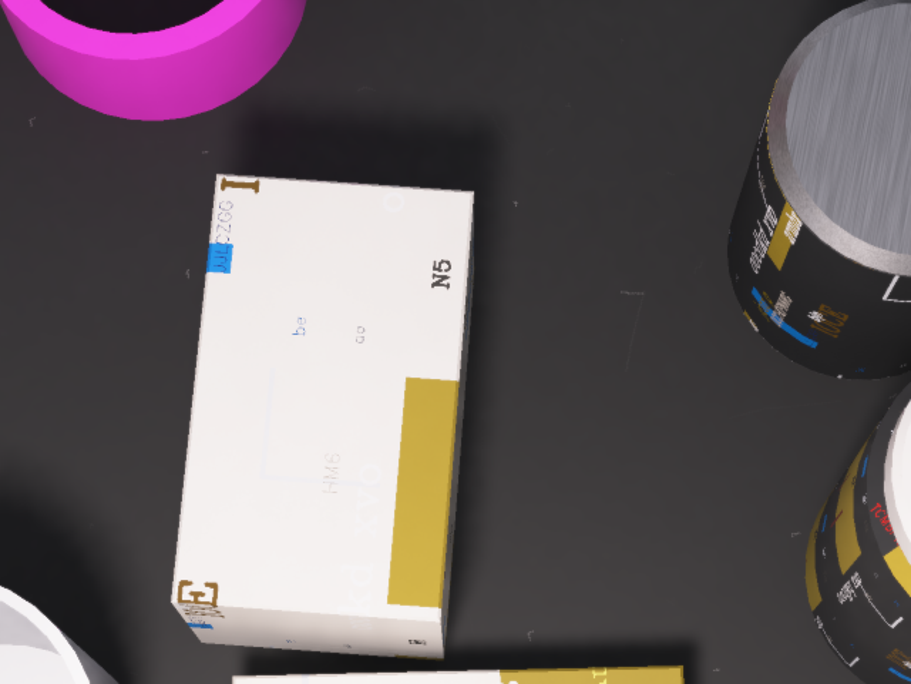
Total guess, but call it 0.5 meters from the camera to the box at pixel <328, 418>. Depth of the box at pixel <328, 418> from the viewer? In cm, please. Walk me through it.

Real span: about 12.9 cm
Edges: (306, 650), (342, 183)
Span in pixels = sqrt((342 - 306)^2 + (650 - 183)^2) = 468 px
Focal length: about 2450 px
Distance = focal length * real span / span in pixels = 2450 * 12.9 / 468 = 67.5 cm
